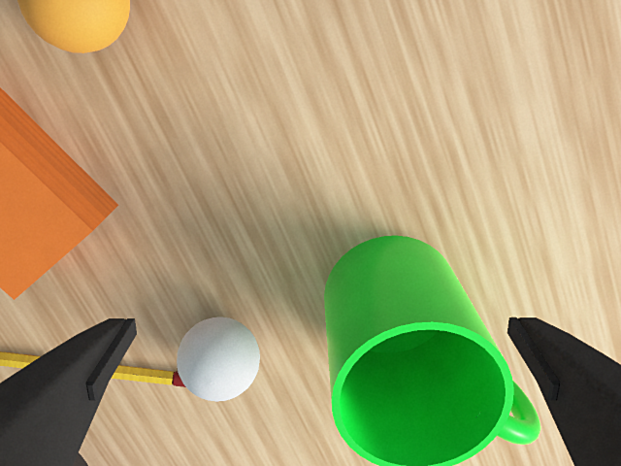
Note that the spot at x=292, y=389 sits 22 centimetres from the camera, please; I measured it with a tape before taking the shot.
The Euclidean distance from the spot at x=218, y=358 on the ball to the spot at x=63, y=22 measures 11 centimetres.
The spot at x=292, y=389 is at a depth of 22 centimetres.
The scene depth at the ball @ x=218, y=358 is 18 centimetres.
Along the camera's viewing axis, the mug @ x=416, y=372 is 20 centimetres out.
